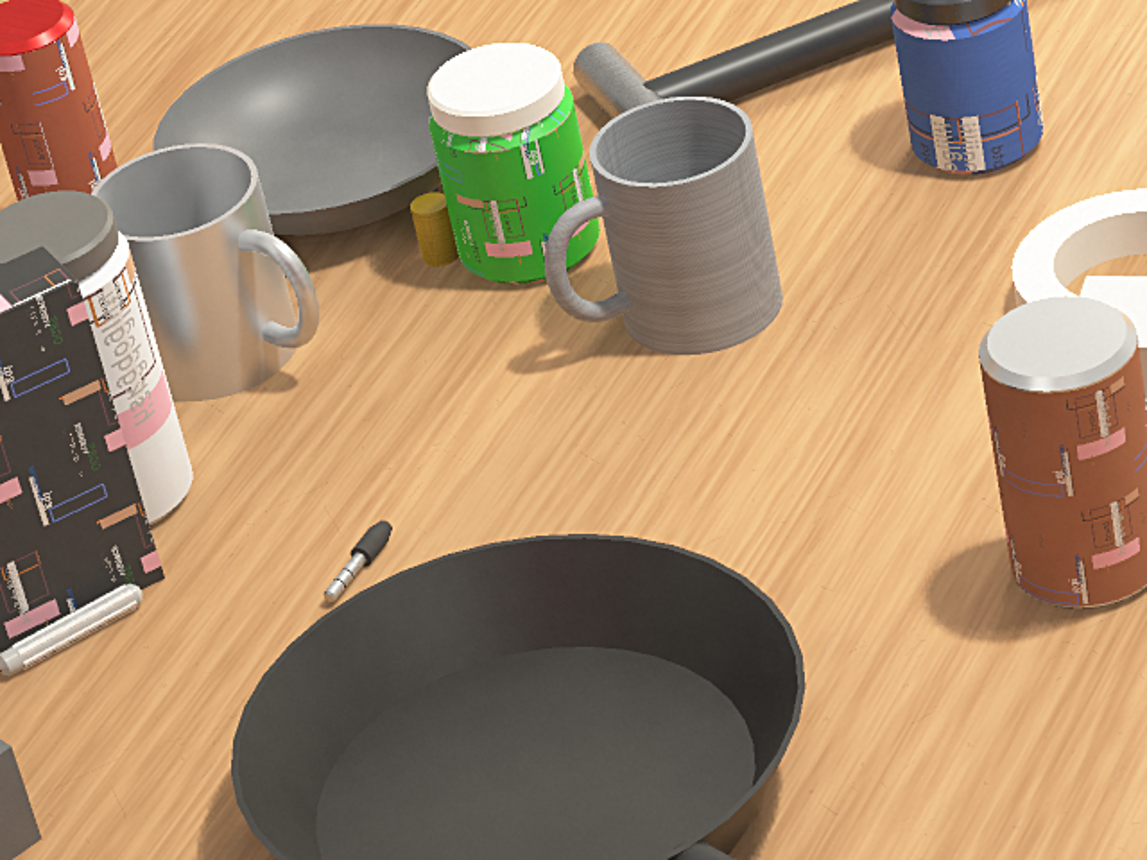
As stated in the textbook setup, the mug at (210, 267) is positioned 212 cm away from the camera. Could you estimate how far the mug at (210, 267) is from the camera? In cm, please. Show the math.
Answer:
Distance = 212.0 cm, as given
So the depth is 212.0 cm.
